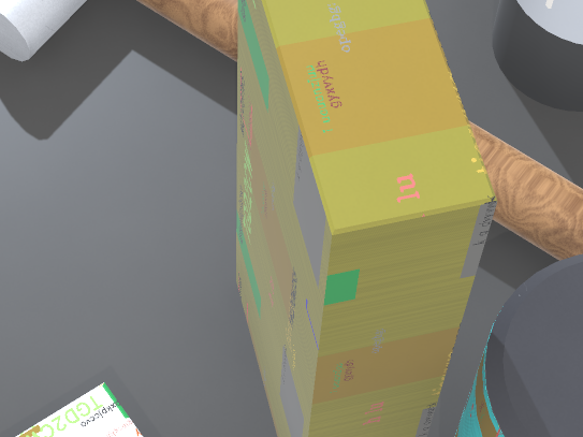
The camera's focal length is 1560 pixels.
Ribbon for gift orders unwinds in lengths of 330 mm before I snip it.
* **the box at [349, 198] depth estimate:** 335 mm
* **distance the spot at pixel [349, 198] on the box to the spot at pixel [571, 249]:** 204 mm
